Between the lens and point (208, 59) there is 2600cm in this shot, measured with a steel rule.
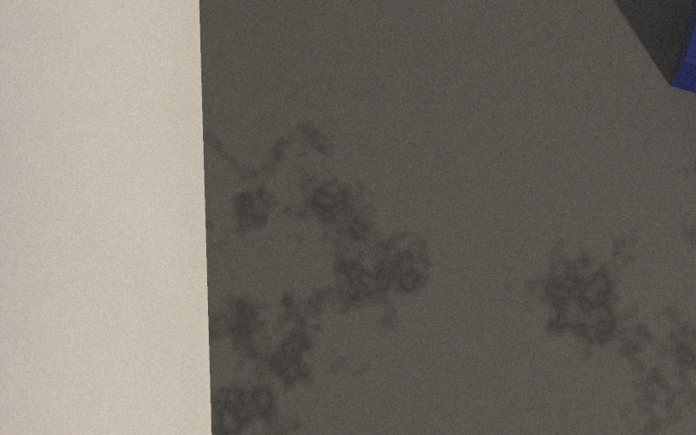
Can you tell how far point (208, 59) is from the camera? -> I think there's been a mix-up: it looks like 61.4cm, not 2600cm.
